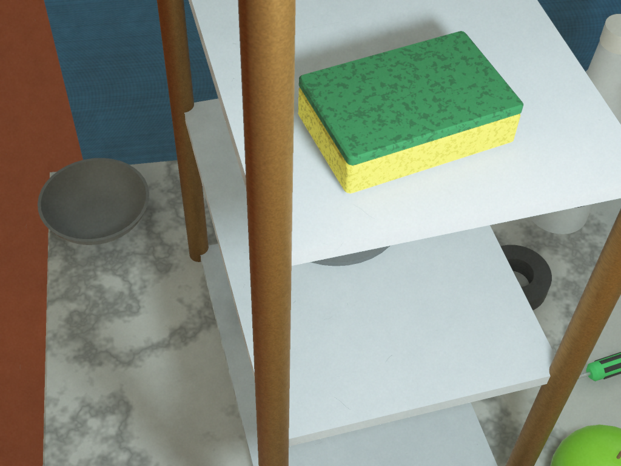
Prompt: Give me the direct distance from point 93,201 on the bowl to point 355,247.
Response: It's about 545 mm.

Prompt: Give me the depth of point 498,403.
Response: Roughly 788 mm from the viewpoint.

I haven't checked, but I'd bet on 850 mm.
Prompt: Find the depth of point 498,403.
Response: Looks like 788 mm.

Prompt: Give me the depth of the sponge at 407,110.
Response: I'd estimate 427 mm.

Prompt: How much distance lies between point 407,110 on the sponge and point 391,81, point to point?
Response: 20 mm

